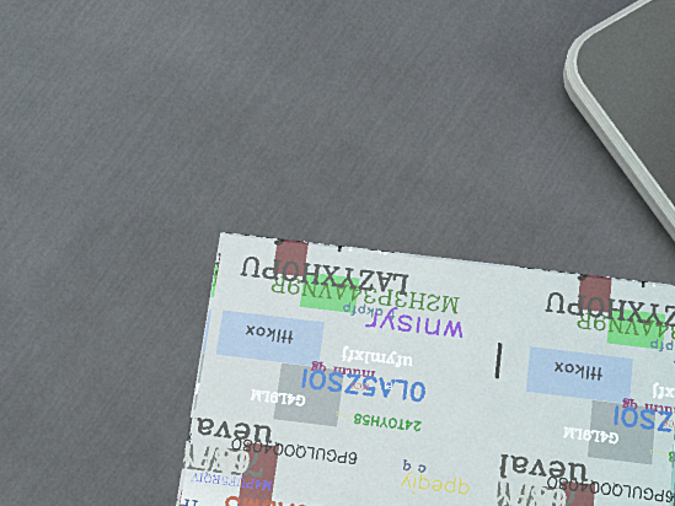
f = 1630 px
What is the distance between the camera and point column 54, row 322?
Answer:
Approximately 32.7 cm
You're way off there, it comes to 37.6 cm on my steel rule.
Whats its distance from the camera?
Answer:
37.6 cm
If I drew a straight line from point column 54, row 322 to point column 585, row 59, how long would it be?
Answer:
Approximately 13.9 cm
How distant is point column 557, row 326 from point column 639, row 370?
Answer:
Approximately 1.9 cm
